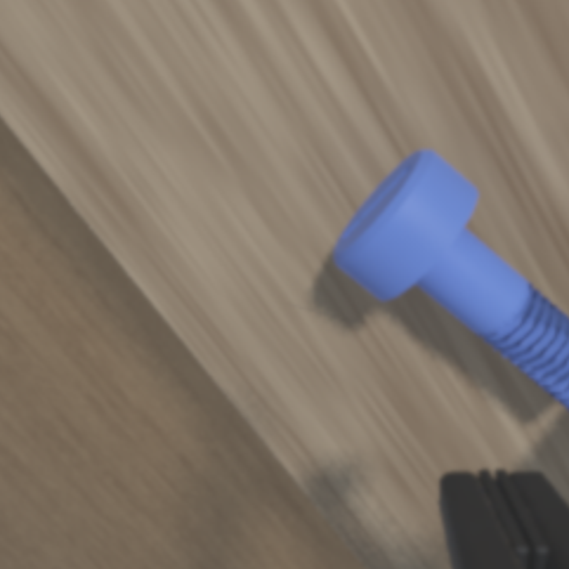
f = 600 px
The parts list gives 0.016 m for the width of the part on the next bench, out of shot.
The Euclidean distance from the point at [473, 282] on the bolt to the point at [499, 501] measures 0.069 m.
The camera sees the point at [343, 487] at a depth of 0.232 m.
